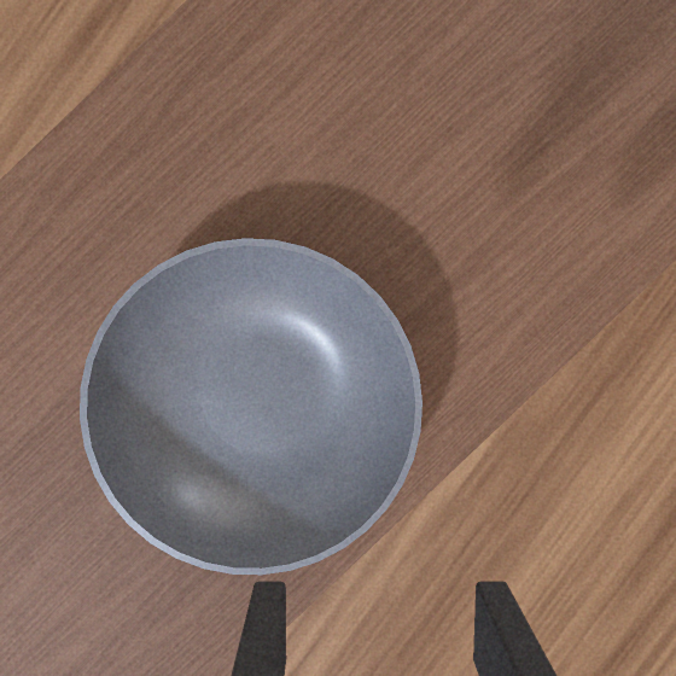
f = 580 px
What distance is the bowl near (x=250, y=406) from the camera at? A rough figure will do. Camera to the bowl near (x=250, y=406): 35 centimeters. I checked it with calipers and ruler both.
35 centimeters
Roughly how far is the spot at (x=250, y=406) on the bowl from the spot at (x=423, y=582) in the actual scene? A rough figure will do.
16 centimeters
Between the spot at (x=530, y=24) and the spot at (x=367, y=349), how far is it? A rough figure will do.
22 centimeters
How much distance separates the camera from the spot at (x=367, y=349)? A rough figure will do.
34 centimeters
